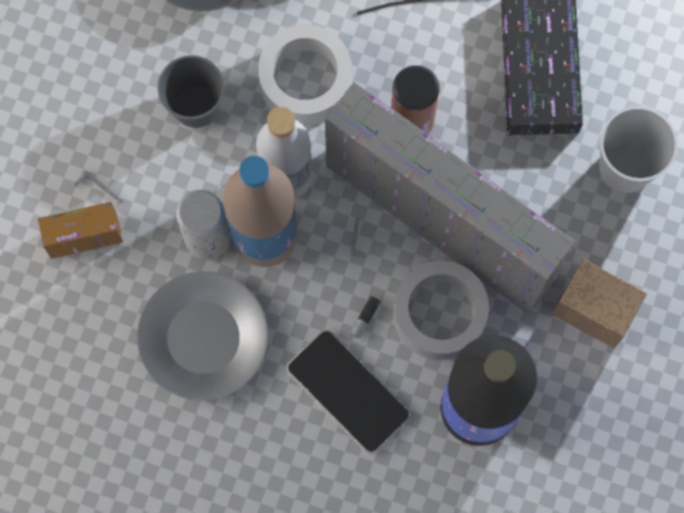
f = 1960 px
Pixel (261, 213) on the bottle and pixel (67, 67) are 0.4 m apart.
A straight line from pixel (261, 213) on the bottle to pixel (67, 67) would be 0.4 m long.
